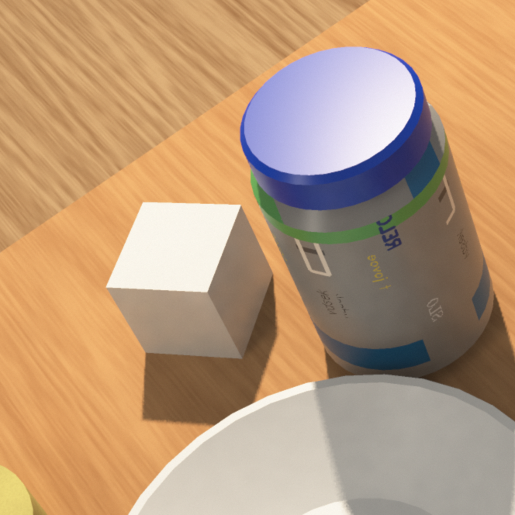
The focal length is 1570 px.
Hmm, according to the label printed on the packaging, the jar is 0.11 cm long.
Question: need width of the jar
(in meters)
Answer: ~0.06 m.

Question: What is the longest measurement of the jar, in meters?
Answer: It looks closer to 0.11 m, so I'd double-check that 0.11 cm.

